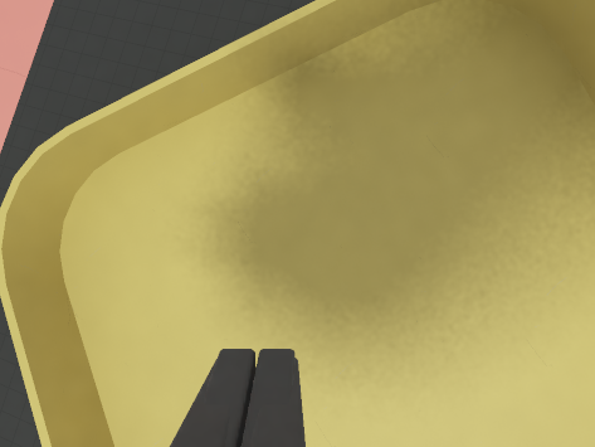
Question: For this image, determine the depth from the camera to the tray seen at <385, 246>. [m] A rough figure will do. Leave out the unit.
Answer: 0.2

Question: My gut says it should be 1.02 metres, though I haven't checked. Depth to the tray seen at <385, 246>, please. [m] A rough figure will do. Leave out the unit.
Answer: 0.2

